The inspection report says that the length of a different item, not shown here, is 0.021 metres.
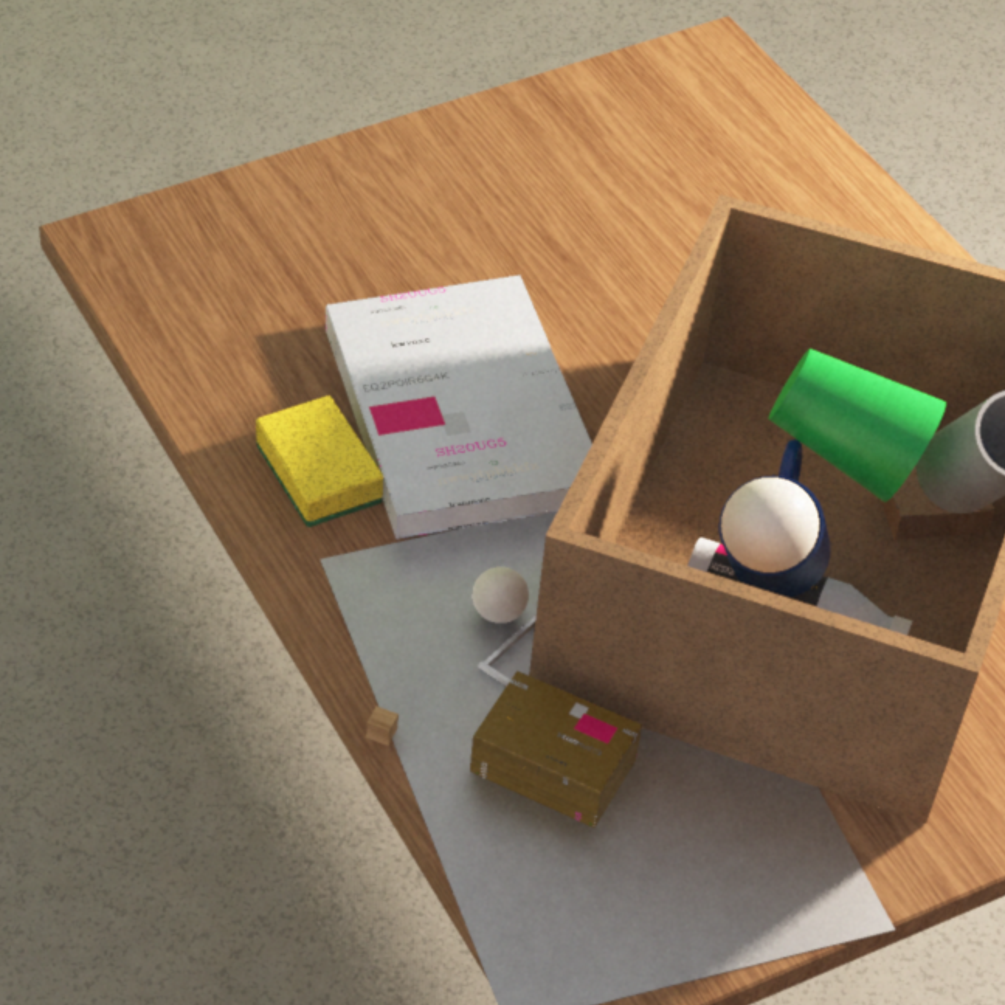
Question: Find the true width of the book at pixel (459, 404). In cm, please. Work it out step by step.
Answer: Distance from the camera: about 191.4 cm
Edge pixels: (361, 436), (558, 370)
Size in pixels = sqrt((558 - 361)^2 + (436 - 370)^2) = 208 px
Focal length: about 2340 px
Actual size = distance from the camera * size in pixels / focal length = 191.4 * 208 / 2340 = 17.0 cm
